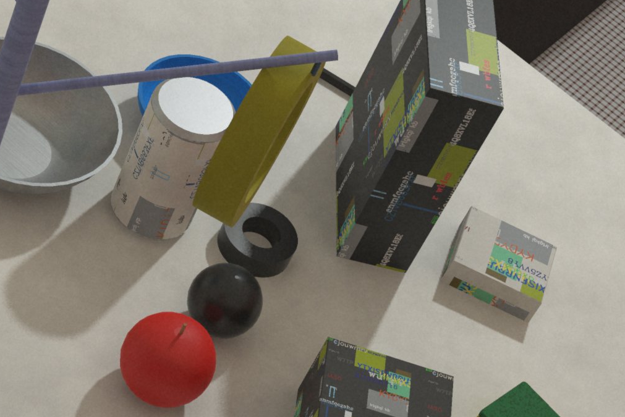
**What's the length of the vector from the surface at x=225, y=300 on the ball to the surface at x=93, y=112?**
0.7 feet.

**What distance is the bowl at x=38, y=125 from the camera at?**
5 feet.

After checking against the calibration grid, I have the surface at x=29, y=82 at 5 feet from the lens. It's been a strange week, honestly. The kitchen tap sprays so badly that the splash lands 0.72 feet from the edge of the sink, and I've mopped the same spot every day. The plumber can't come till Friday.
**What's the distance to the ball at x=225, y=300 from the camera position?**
4.6 feet.

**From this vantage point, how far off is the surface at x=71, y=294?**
4.7 feet.

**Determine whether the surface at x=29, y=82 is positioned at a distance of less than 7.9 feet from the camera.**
Yep.

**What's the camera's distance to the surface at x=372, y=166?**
4.9 feet.

